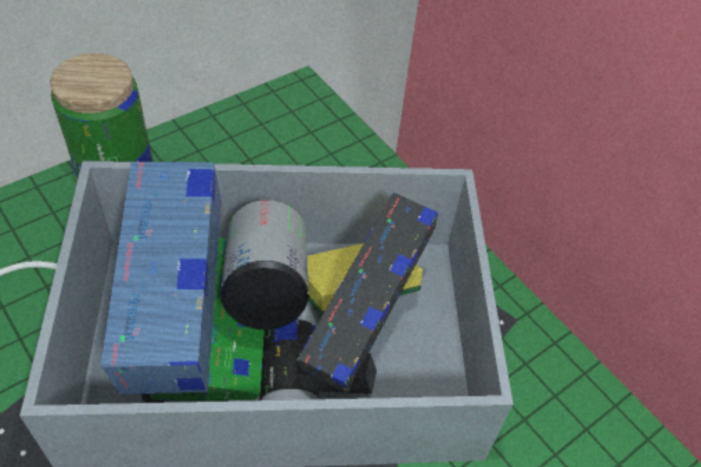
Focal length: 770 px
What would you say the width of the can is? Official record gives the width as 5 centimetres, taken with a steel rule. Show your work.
Real size ≈ 5.0 cm, as given
There's nothing to calculate: the width is 5.0 cm.
